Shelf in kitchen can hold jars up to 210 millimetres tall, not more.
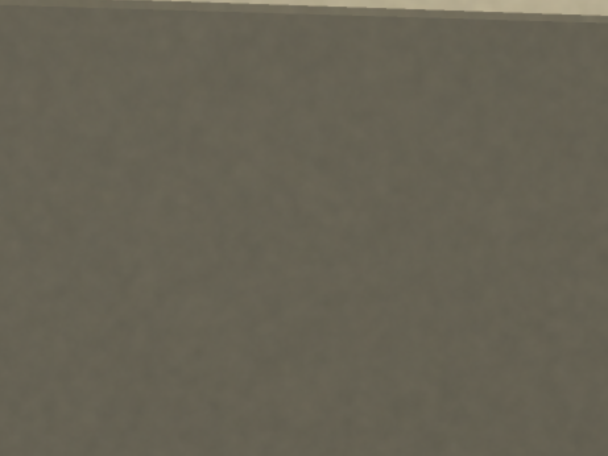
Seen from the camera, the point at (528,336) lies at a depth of 271 millimetres.
